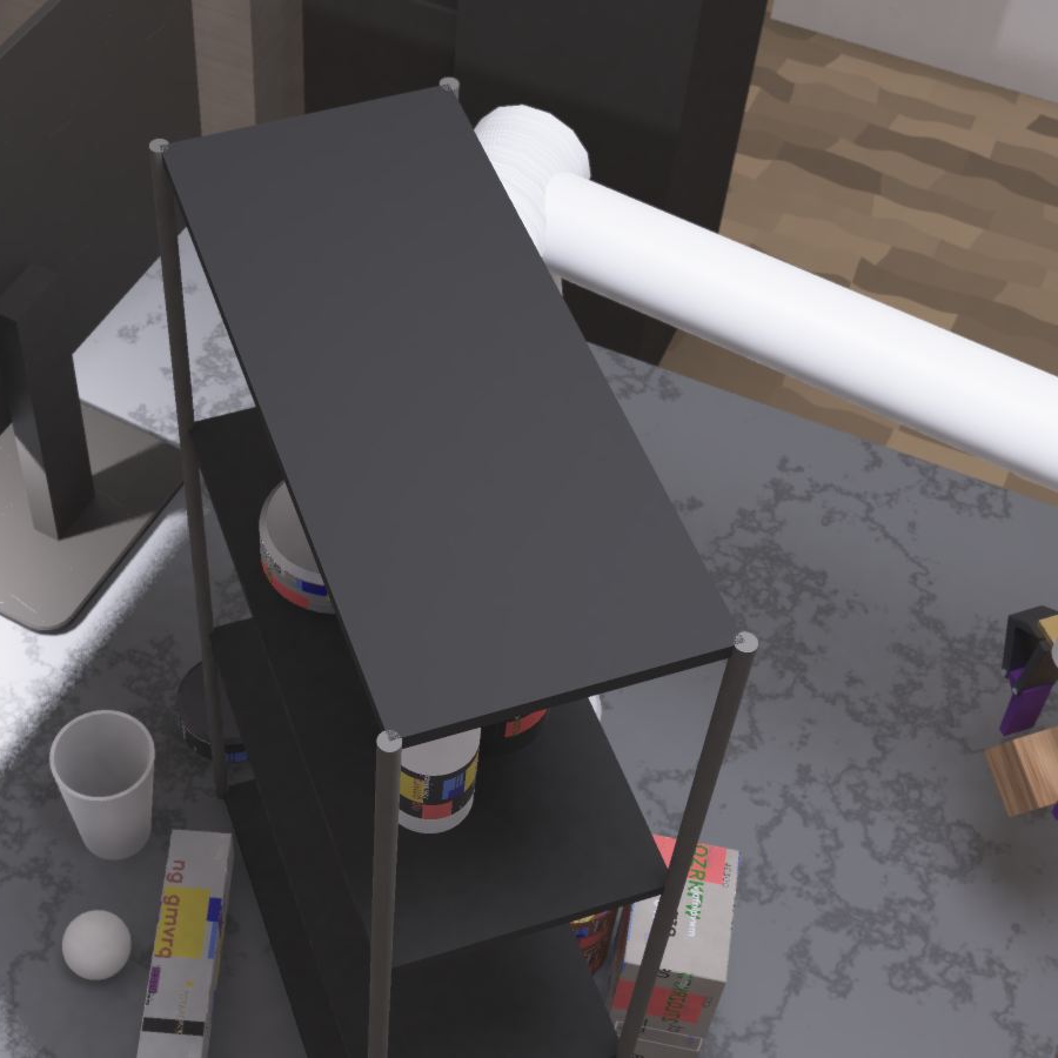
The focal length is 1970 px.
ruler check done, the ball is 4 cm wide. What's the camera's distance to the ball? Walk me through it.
Actual size = 4.0 cm (as stated)
Opposite edges: (72, 969), (120, 921)
Size in pixels = sqrt((120 - 72)**2 + (969 - 921)**2) = 68 px
Distance from the camera = focal length * actual size / size in pixels = 1970 * 4.0 / 68 = 115.9 cm
